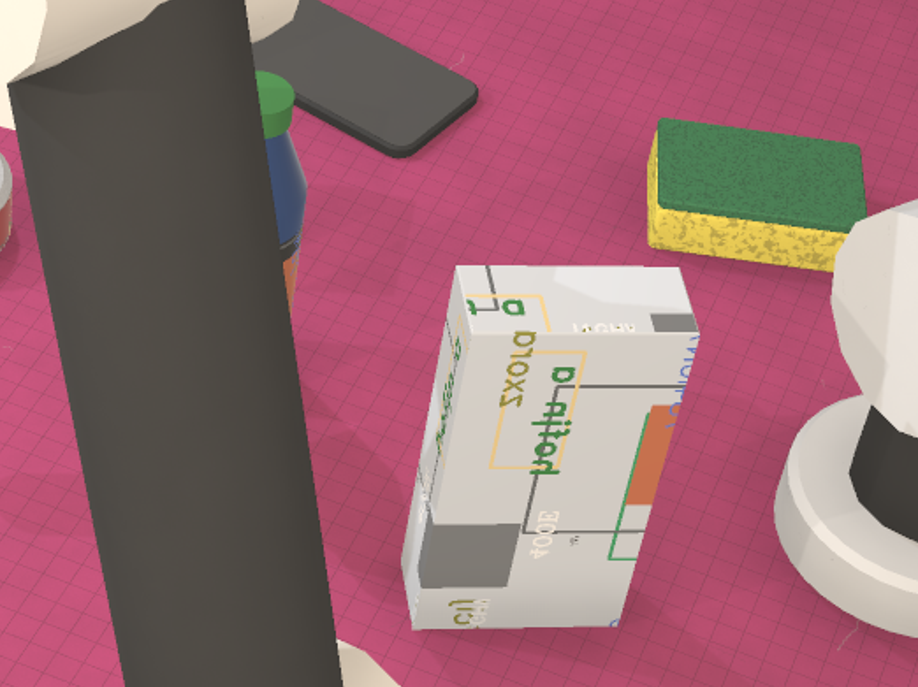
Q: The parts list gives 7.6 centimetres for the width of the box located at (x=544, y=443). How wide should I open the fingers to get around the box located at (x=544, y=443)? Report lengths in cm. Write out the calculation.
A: Real size = 7.6 cm, as given
Answer: 7.6 cm
